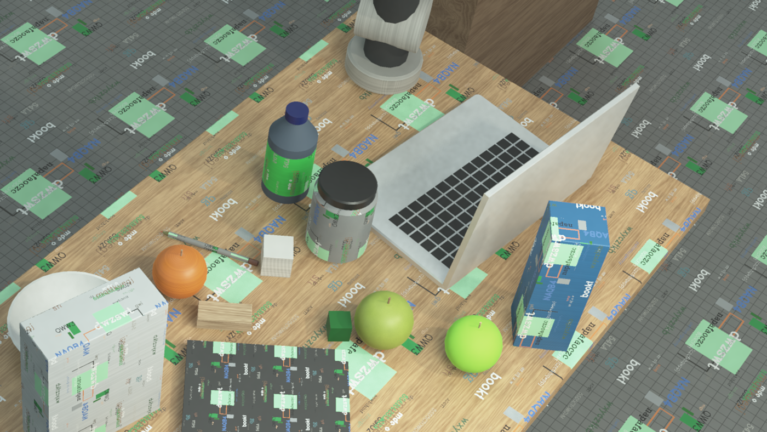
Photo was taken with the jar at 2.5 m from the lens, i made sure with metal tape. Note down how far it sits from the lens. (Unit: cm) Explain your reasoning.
Distance ≈ 250.0 cm (given)
No estimate is needed, so the answer is 250.0 cm.
